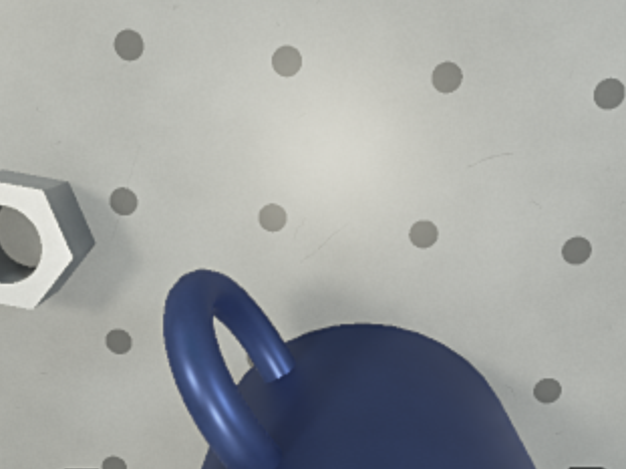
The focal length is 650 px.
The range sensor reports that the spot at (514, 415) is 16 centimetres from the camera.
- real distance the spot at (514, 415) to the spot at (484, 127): 7.1 centimetres
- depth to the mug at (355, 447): 10.1 centimetres
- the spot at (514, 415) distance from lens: 16 centimetres
